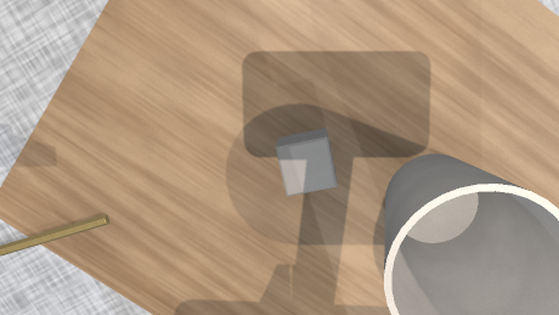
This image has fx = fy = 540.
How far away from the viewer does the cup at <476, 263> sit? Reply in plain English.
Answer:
It's roughly 27.8 centimetres from the lens.
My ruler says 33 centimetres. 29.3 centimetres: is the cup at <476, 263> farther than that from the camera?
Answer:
Yes.
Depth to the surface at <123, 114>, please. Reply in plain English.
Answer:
36.8 centimetres from the camera.
